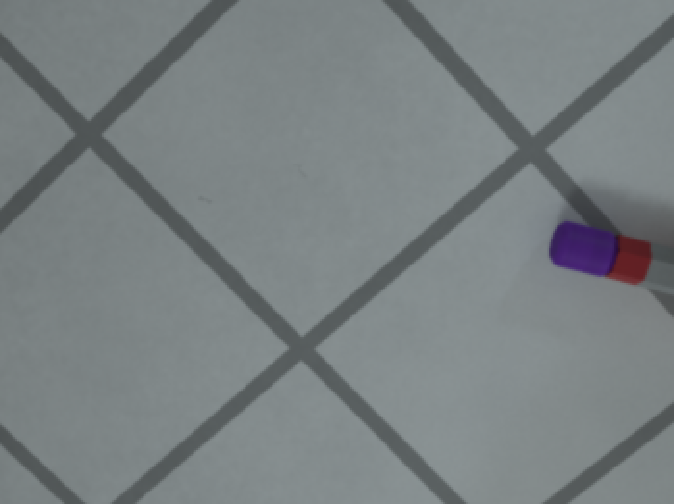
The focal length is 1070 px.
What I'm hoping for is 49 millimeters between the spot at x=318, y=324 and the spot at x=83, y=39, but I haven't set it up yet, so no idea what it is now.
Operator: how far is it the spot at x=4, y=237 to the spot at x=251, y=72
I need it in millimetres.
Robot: 55
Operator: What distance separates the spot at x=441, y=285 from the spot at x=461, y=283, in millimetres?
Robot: 3
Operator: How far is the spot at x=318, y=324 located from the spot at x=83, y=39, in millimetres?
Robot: 66
